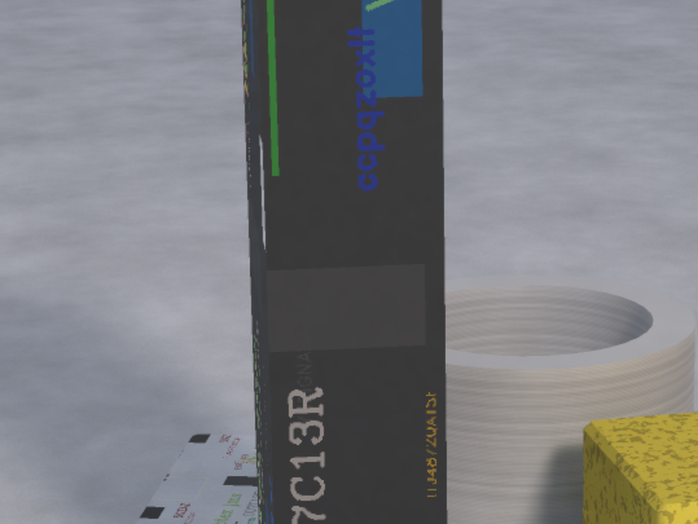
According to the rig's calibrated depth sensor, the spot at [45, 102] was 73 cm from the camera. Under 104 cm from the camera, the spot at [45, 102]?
yes

